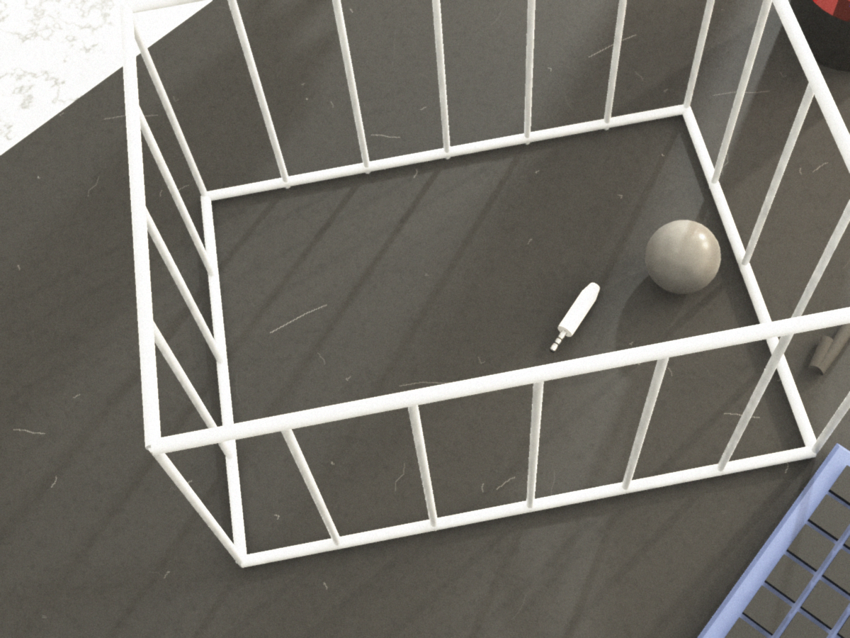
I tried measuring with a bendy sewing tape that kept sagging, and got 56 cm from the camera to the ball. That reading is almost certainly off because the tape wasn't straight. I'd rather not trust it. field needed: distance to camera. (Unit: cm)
56.9 cm.
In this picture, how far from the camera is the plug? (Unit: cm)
58.8 cm.
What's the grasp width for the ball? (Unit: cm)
3.9 cm.
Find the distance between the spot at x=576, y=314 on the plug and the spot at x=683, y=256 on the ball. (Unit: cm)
6.4 cm.
